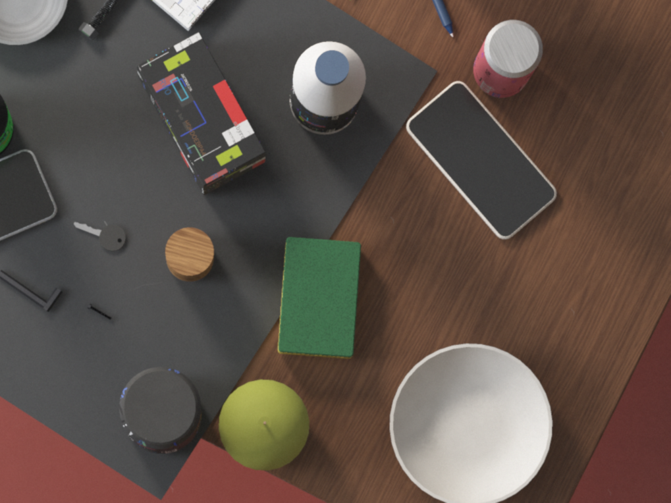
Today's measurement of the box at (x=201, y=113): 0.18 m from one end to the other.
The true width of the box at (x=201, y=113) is 0.09 m.
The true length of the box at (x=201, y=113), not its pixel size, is 0.18 m.
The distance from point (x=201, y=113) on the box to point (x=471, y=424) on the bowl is 0.51 m.
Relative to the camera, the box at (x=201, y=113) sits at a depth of 4.05 m.
